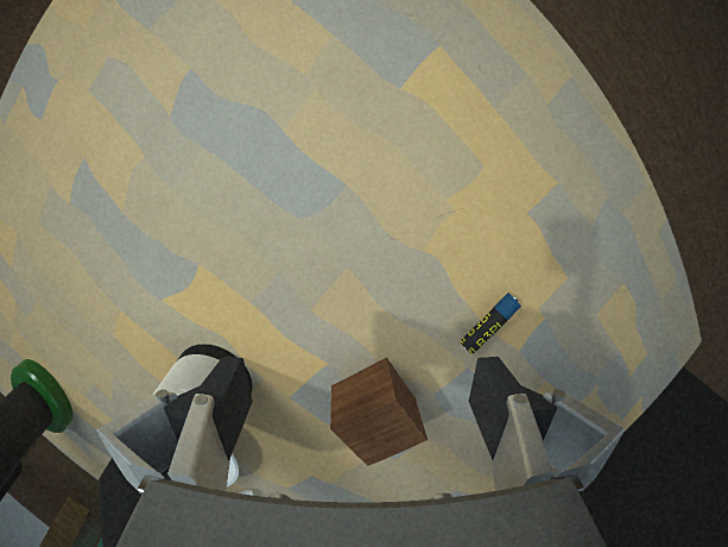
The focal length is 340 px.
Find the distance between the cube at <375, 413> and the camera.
19.9 cm
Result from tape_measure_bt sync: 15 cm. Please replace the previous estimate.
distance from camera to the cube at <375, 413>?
15 cm
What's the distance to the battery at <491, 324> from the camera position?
16.9 cm
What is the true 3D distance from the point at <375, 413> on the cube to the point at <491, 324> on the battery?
7.5 cm
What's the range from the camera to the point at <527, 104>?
14.2 cm
